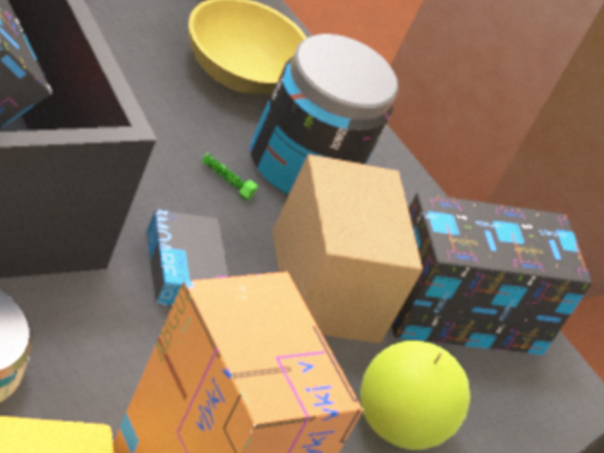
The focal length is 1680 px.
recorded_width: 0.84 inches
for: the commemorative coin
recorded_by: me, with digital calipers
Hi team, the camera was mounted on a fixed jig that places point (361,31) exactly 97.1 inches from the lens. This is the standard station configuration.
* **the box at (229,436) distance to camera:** 27 inches
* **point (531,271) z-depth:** 36.1 inches
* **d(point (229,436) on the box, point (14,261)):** 8.7 inches
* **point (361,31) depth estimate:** 97.1 inches
